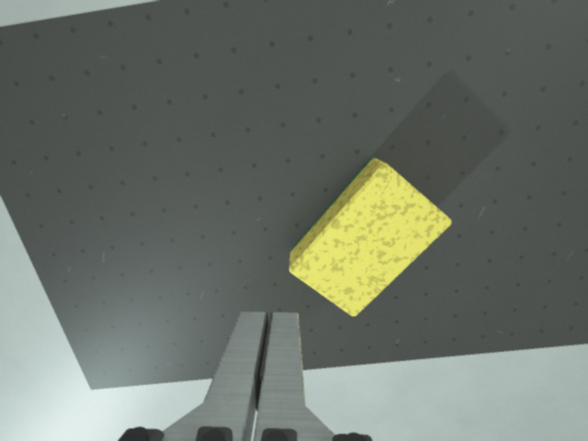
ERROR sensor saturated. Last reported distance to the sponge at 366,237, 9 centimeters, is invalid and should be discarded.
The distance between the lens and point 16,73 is 20 centimeters.
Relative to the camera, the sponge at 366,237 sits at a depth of 20 centimeters.
